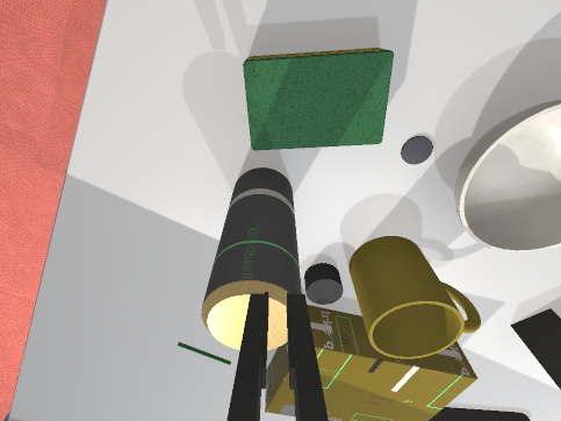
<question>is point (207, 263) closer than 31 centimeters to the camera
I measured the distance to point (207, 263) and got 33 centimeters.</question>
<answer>No.</answer>
